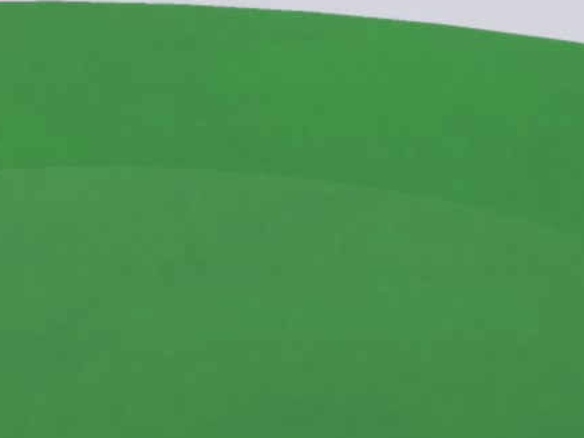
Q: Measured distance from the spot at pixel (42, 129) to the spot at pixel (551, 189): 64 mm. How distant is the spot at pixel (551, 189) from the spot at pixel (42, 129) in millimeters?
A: 64 mm.
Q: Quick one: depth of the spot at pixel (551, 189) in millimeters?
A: 274 mm.
